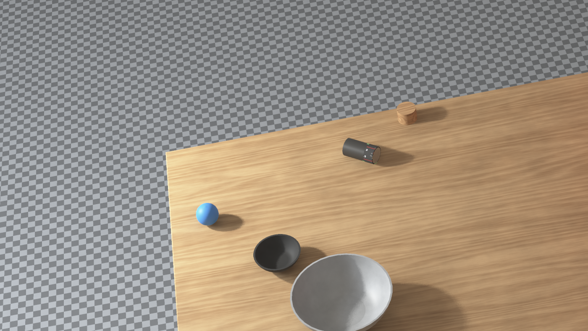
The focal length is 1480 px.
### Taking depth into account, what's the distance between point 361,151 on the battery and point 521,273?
That's roughly 0.39 meters.

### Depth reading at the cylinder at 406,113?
Approximately 2.69 meters.

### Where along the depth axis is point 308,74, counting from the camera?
Somewhere near 4.11 meters.

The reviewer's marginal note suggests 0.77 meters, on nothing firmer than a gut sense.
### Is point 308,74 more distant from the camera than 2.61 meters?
Yes

